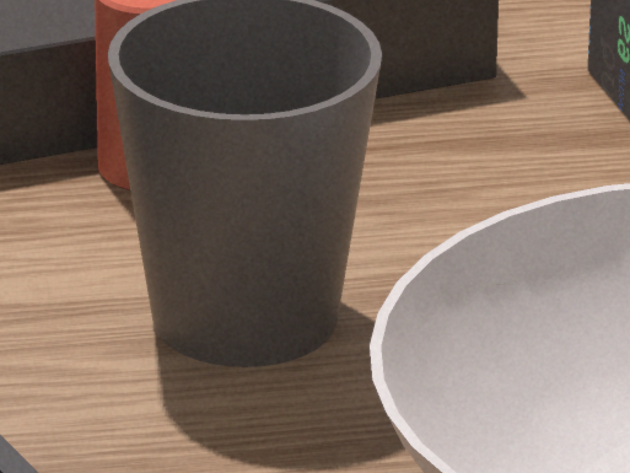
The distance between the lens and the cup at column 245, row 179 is 117 cm.
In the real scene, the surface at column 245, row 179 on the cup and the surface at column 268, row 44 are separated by 7 cm, point to point.
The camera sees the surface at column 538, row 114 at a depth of 134 cm.
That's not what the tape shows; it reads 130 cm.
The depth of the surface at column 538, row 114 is 130 cm.
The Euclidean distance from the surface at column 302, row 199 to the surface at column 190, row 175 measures 3 cm.
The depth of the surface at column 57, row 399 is 116 cm.
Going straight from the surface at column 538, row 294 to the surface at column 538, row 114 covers 16 cm.
